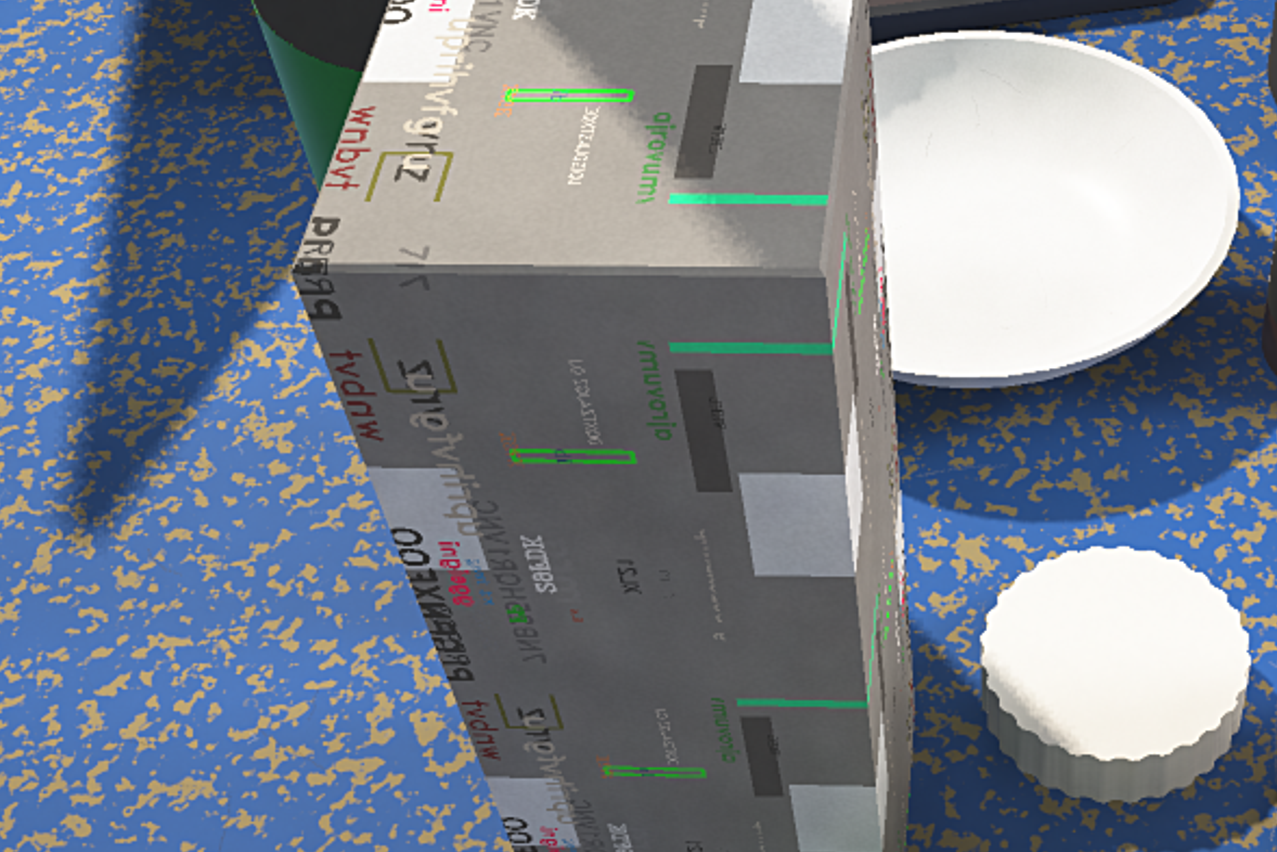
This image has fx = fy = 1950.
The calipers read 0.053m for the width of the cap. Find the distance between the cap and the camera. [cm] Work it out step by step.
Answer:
Actual size ~ 5.3 cm, as given
Opposite edges: (981, 674), (1247, 674)
Size in pixels = 1247 - 981 = 266 px
Depth = focal length * actual size / size in pixels = 1950 * 5.3 / 266 = 38.9 cm
